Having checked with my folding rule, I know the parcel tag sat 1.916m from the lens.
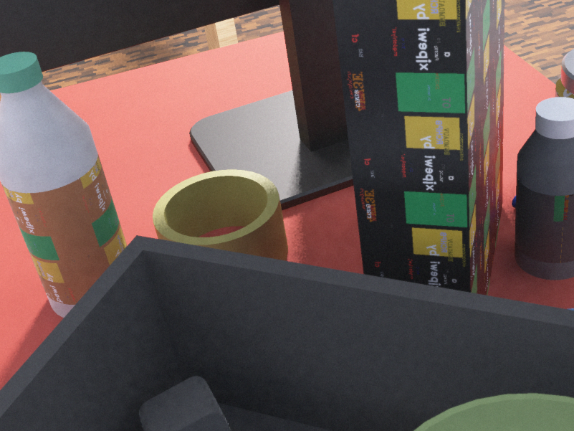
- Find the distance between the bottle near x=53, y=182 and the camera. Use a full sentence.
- The bottle near x=53, y=182 has a depth from the camera of 0.559m.
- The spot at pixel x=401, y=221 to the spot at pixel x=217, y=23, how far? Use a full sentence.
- A straight line from the spot at pixel x=401, y=221 to the spot at pixel x=217, y=23 would be 1.695m long.
